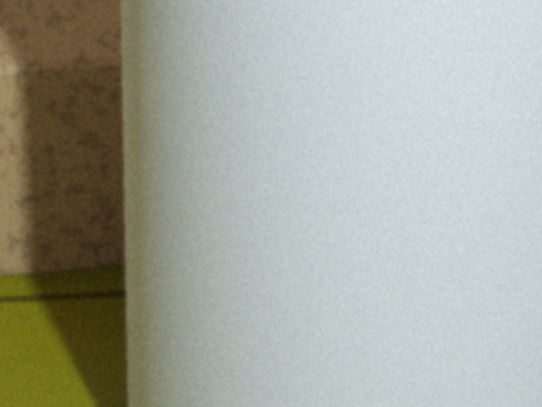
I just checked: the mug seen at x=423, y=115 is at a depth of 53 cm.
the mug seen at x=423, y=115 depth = 53 cm
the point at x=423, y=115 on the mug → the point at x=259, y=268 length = 3 cm
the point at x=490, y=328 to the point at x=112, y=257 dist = 9 cm
